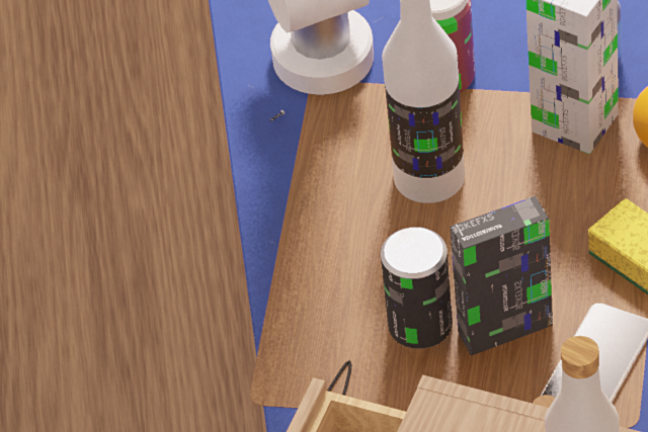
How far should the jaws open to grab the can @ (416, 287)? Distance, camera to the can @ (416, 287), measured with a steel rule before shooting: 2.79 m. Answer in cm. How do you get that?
Distance from the camera ≈ 279.0 cm (your figure)
Edge pixels: (385, 290), (449, 285)
Apparent size = √((449 − 385)² + (290 − 285)²) = 64 px
Focal length ≈ 3150 px
Real size = distance from the camera × apparent size / focal length = 279.0 × 64 / 3150 = 5.7 cm
